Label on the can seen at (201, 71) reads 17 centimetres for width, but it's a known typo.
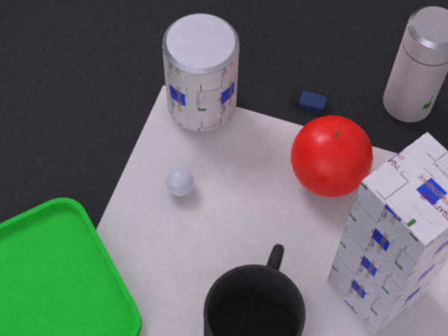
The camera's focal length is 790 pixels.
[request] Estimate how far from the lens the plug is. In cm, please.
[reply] Estimated at 85.4 centimetres.
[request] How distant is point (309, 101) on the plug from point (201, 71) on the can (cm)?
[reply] Approximately 15.5 centimetres.
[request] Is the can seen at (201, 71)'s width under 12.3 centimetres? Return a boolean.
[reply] True
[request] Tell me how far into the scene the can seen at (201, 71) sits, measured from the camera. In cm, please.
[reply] Close to 74.7 centimetres.
